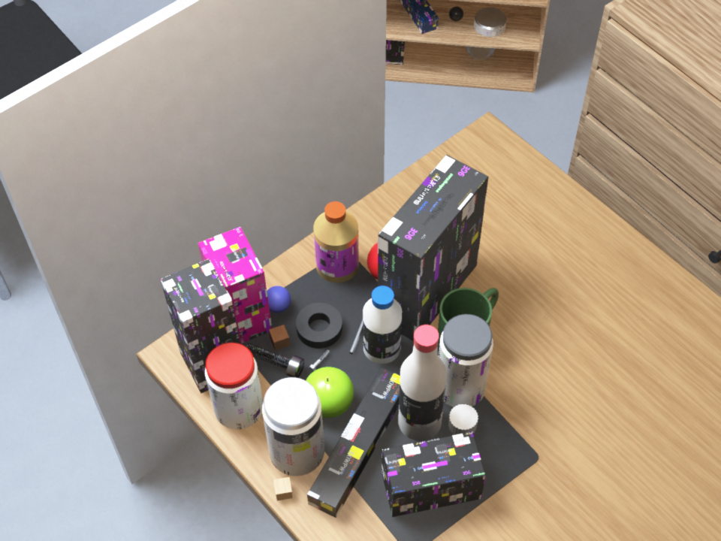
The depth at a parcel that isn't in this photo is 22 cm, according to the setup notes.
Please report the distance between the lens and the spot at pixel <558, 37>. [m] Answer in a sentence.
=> Measured from the camera, the spot at pixel <558, 37> is 3.3 m away.
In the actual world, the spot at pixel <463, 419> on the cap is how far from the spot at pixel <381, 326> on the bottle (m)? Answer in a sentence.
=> A straight line from the spot at pixel <463, 419> on the cap to the spot at pixel <381, 326> on the bottle would be 0.17 m long.
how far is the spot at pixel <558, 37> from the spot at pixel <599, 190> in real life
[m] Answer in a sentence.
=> In the real scene, the spot at pixel <599, 190> and the spot at pixel <558, 37> are separated by 0.79 m, point to point.
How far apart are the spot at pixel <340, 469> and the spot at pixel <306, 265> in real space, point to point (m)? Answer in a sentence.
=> The 3D distance between the spot at pixel <340, 469> and the spot at pixel <306, 265> comes to 0.36 m.
